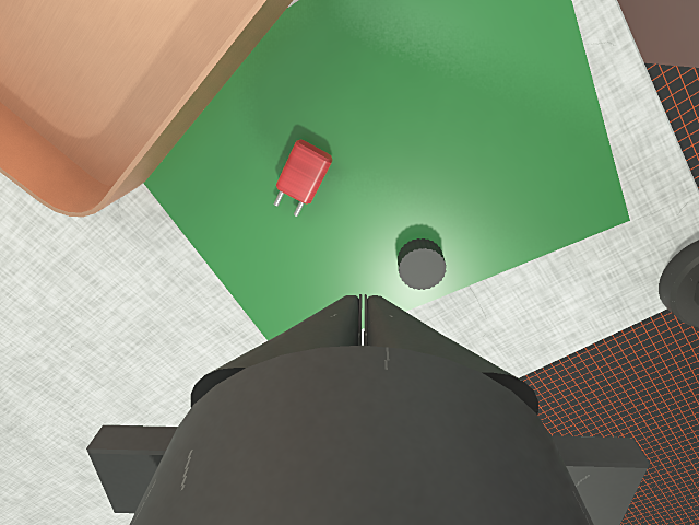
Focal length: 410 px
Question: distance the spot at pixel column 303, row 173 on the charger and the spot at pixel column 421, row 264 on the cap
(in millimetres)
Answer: about 128 mm

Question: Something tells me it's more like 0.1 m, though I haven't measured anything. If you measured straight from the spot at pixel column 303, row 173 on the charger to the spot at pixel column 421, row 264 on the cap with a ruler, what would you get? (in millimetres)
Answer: about 128 mm

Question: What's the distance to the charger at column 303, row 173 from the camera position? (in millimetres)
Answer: about 334 mm

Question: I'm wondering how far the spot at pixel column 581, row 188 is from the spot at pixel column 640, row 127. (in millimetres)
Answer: about 59 mm

